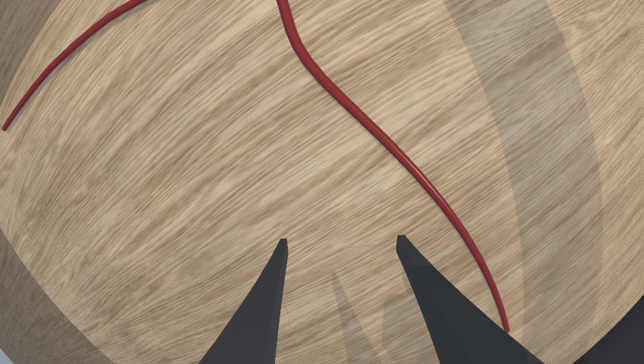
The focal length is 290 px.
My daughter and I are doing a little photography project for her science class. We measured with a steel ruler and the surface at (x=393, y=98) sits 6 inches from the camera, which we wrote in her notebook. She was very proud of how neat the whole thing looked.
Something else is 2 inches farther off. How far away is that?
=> 8 inches
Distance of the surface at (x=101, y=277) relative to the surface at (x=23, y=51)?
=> 52 inches
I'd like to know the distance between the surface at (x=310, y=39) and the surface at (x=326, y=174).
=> 3 inches
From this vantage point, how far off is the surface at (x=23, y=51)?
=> 26 inches
